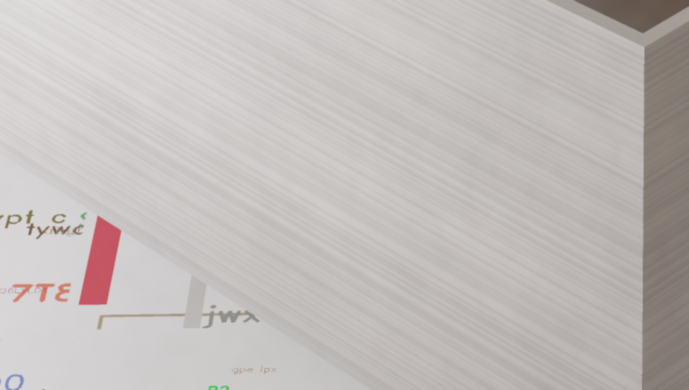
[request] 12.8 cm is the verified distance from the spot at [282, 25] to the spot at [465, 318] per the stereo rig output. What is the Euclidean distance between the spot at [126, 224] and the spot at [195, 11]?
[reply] A straight line from the spot at [126, 224] to the spot at [195, 11] would be 14.8 cm long.
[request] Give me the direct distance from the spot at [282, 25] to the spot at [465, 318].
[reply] A straight line from the spot at [282, 25] to the spot at [465, 318] would be 12.8 cm long.
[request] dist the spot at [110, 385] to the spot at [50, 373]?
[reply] Going straight from the spot at [110, 385] to the spot at [50, 373] covers 2.7 cm.
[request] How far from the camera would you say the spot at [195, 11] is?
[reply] The camera is separated from the spot at [195, 11] by 105.6 cm.
